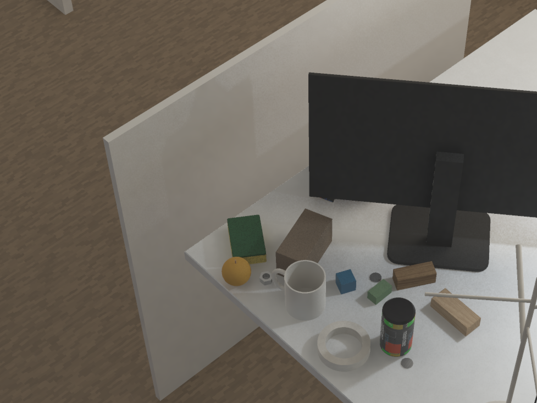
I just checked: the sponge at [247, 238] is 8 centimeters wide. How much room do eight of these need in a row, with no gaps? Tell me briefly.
That would be 64 centimeters.
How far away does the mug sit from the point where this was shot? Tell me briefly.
That's 278 centimeters.
